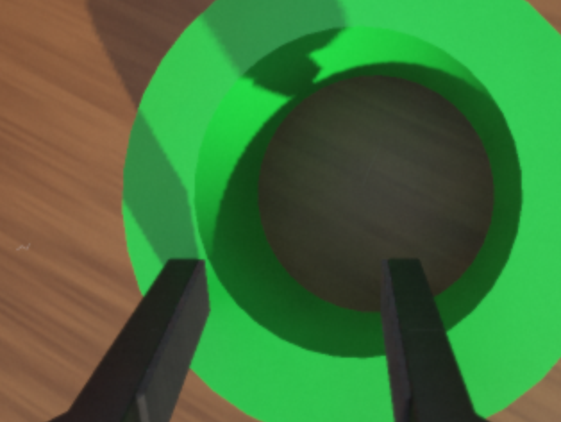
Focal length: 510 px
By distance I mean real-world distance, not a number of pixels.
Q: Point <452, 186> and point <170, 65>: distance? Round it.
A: approximately 4 inches
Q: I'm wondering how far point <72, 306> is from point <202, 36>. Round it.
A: approximately 5 inches
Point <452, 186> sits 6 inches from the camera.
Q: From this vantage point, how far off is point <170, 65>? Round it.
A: approximately 5 inches
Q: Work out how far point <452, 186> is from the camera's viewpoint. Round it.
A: 6 inches
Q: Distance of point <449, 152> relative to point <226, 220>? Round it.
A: approximately 3 inches
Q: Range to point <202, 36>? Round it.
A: approximately 5 inches
